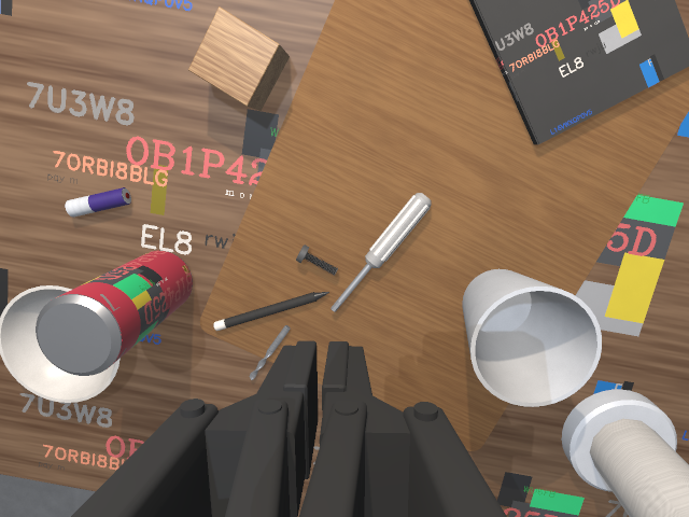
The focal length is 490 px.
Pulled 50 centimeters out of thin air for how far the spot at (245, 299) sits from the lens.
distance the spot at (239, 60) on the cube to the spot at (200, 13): 7.5 centimeters
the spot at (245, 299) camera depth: 42.3 centimeters
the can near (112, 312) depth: 29.4 centimeters
